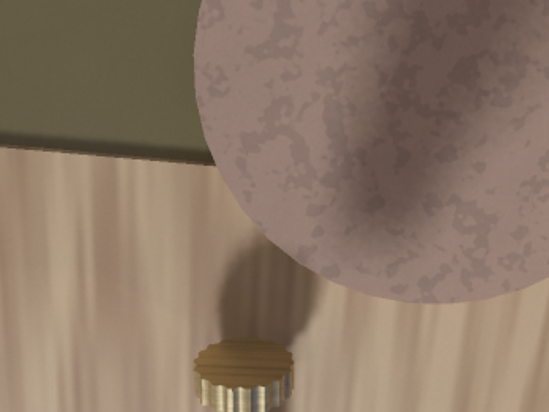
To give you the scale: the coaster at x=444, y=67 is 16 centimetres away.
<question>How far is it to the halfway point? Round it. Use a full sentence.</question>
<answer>Going by the figure you gave, it's 8 centimetres.</answer>
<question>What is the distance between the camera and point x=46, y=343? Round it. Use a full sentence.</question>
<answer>Measured from the camera, point x=46, y=343 is 20 centimetres away.</answer>
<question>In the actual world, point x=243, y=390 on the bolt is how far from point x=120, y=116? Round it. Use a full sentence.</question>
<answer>The vector from point x=243, y=390 on the bolt to point x=120, y=116 has a length of 6 centimetres.</answer>
